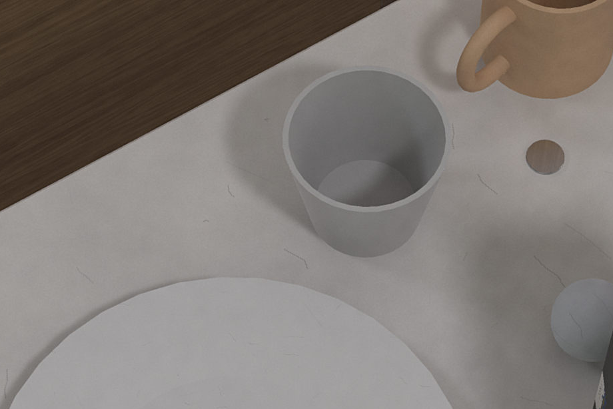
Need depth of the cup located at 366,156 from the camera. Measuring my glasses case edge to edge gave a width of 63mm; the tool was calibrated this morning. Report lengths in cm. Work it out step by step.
Real size ≈ 8.5 cm
Edges: (298, 188), (449, 125)
Apparent size = √((449 − 298)² + (188 − 125)²) = 164 px
Focal length ≈ 2250 px
Depth = focal length × real size / apparent size = 2250 × 8.5 / 164 = 116.6 cm
